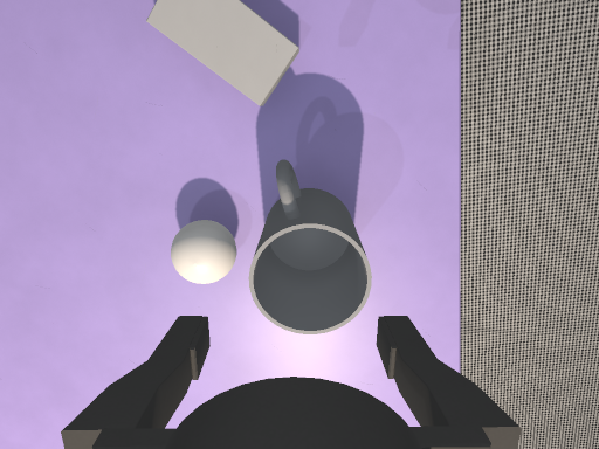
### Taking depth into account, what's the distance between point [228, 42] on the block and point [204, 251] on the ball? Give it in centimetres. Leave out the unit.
16.2

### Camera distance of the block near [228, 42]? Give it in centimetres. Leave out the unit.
27.8

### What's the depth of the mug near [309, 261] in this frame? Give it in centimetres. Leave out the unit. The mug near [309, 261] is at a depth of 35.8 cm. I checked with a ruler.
35.8

